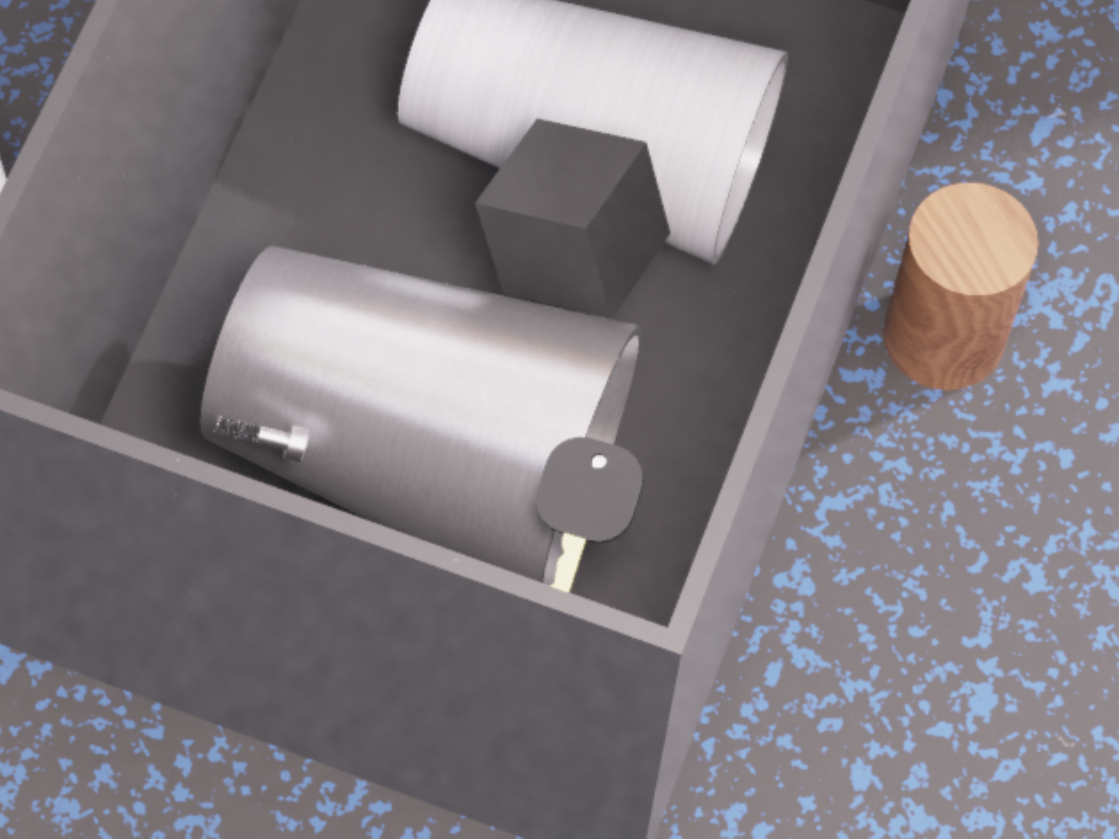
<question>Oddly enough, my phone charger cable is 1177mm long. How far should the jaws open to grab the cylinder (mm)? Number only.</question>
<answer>35</answer>
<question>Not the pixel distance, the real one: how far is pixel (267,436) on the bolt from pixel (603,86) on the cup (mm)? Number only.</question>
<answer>149</answer>
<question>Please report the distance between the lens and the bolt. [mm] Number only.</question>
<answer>971</answer>
